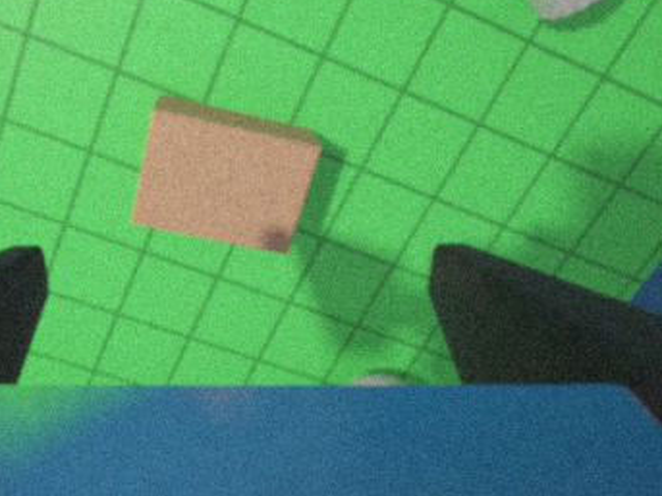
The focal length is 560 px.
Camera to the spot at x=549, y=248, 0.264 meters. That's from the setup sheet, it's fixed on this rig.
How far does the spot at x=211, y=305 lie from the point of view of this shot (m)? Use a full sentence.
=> The z-distance from the camera to the spot at x=211, y=305 is 0.247 meters.
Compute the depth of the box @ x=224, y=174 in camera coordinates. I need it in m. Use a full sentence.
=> In camera coordinates, the box @ x=224, y=174 has a depth of 0.193 meters.
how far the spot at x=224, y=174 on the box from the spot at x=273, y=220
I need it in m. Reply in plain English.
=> Straight-line distance, the spot at x=224, y=174 on the box to the spot at x=273, y=220: 0.026 meters.
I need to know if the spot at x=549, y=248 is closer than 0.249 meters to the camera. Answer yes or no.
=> No.
